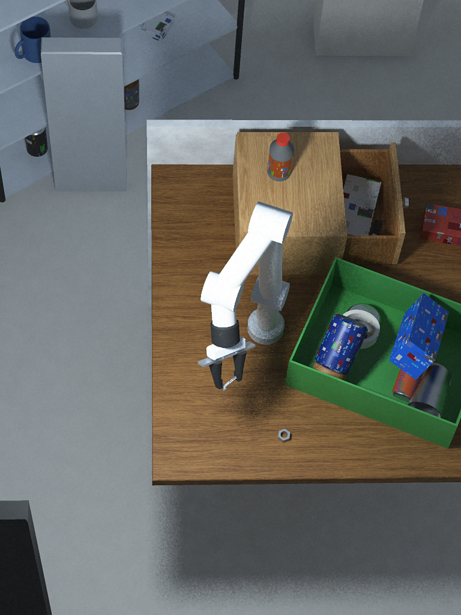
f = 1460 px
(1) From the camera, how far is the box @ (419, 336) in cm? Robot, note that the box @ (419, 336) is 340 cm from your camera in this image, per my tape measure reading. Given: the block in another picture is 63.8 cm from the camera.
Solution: The camera is 340 cm from the box @ (419, 336).
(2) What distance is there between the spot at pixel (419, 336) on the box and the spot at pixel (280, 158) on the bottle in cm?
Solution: It comes to 56 cm.
